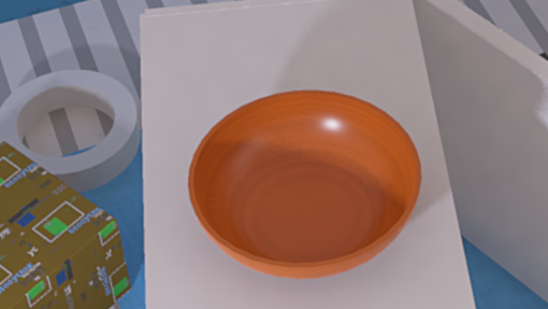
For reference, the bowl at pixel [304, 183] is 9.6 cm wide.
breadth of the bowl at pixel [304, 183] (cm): 9.6
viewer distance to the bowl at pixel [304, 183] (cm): 66.3
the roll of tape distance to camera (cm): 91.7
